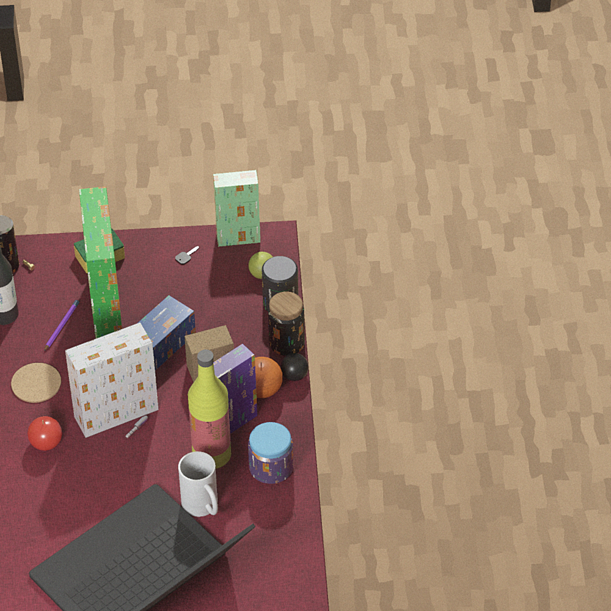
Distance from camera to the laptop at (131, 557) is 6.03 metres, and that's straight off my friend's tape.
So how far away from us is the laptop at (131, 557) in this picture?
The depth of the laptop at (131, 557) is 6.03 metres.

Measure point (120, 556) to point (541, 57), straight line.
The segment joining point (120, 556) and point (541, 57) has a length of 3.67 metres.

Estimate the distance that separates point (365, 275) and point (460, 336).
Straight-line distance, point (365, 275) to point (460, 336): 0.44 metres.

